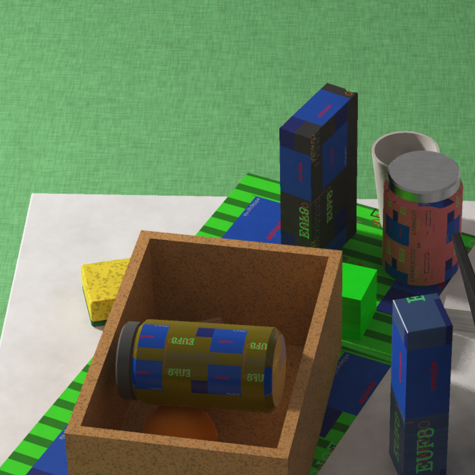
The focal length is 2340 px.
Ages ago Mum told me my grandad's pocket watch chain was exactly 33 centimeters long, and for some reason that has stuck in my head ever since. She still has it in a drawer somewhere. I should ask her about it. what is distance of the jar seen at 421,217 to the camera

235 centimeters

